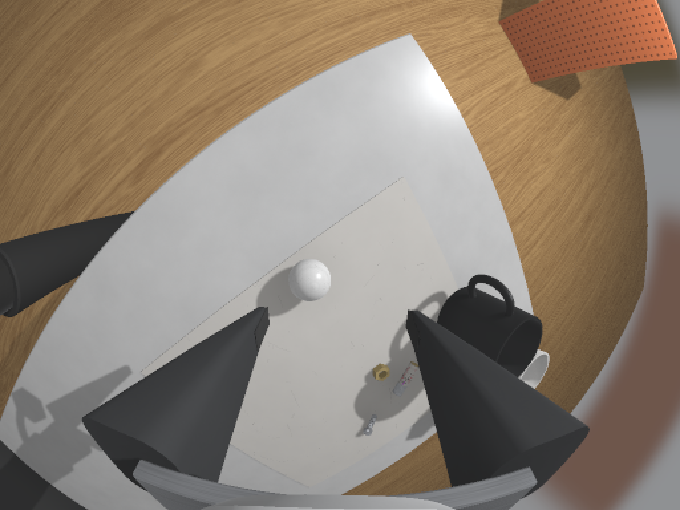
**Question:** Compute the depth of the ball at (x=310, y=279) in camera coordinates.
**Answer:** 24 cm

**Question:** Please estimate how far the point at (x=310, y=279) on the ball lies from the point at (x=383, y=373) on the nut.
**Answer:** 18 cm

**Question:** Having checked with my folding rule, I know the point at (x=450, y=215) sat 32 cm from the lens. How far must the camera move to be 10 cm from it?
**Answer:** 22 cm

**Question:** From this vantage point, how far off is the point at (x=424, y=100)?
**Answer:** 27.8 cm

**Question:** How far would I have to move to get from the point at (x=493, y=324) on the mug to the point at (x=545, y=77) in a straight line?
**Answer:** 178.4 cm

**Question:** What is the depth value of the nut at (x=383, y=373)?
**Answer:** 33.7 cm

